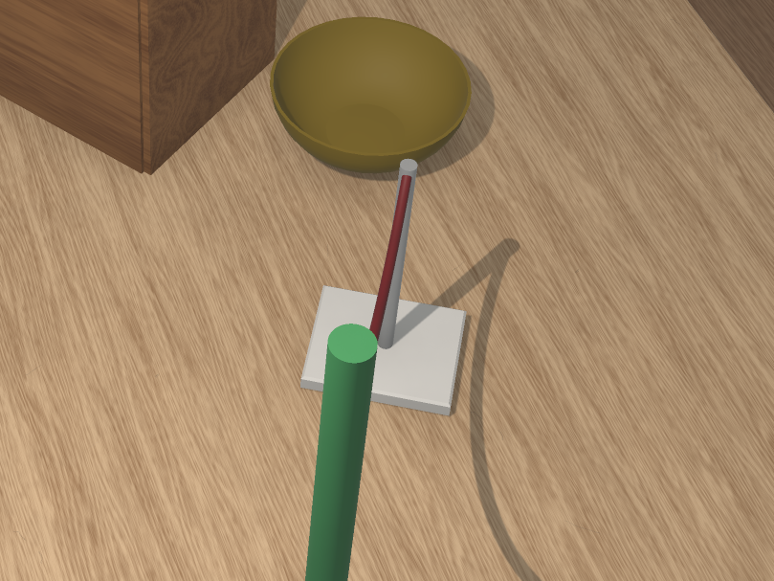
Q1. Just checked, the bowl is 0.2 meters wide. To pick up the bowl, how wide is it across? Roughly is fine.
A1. 0.2 meters

